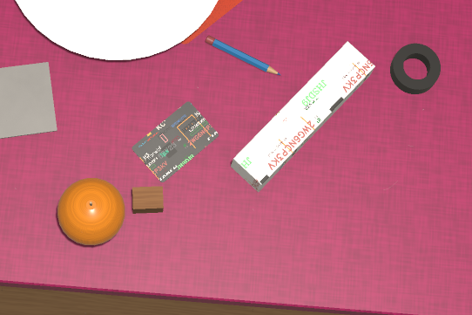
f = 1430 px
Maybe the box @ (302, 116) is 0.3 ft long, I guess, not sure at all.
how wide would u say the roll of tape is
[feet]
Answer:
The true width of the roll of tape is 0.2 ft.
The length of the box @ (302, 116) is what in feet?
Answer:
Along its longest axis, the box @ (302, 116) measures 0.6 ft.
